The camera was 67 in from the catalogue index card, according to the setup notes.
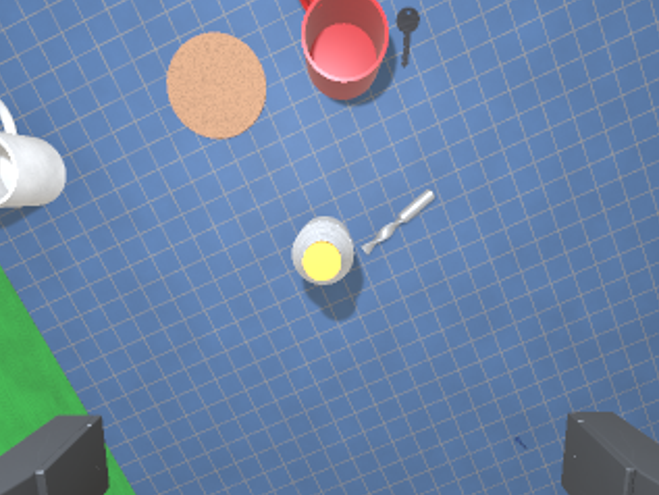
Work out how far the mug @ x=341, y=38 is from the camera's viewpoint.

21.7 in

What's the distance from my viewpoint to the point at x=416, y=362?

23.1 in

